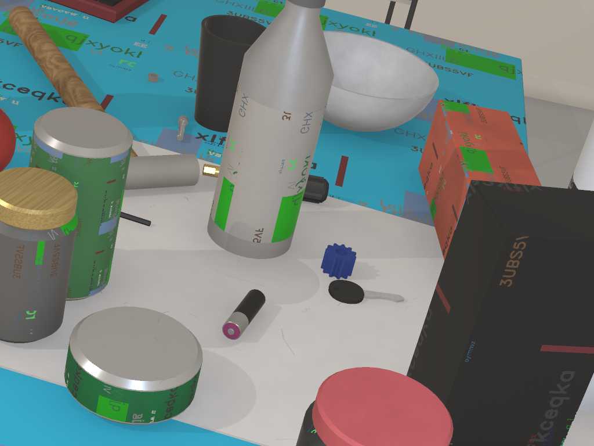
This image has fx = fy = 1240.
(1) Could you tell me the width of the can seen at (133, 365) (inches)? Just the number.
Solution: 3.2
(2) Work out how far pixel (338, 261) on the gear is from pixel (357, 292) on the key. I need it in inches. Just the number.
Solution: 1.2
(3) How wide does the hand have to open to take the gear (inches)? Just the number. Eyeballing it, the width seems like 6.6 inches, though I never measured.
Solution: 0.9
